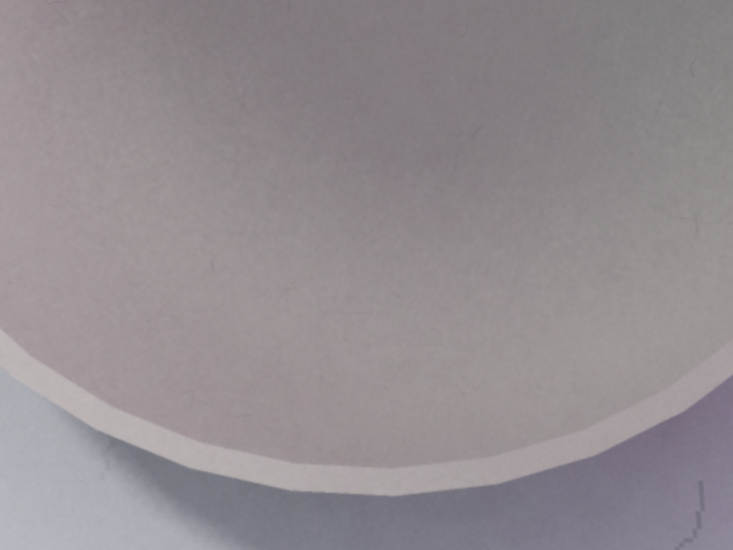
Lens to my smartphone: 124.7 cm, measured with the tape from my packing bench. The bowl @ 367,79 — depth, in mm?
Approximately 292 millimetres.
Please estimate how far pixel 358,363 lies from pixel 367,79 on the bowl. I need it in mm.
Approximately 40 millimetres.
